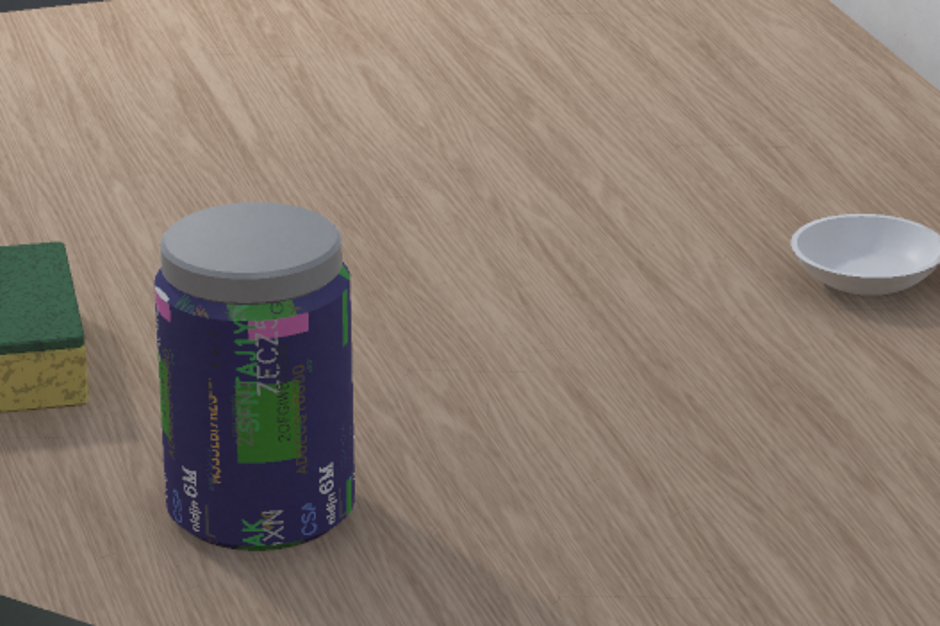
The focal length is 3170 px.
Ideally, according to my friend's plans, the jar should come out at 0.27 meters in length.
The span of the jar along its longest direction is 0.15 meters.
